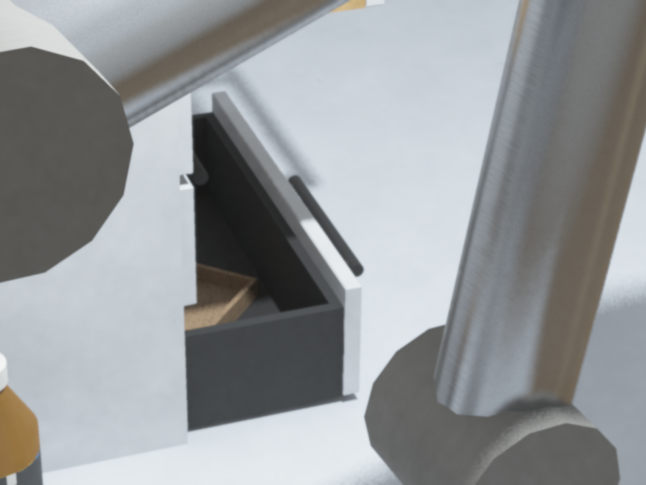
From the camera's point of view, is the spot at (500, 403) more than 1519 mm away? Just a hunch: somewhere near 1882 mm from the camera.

no

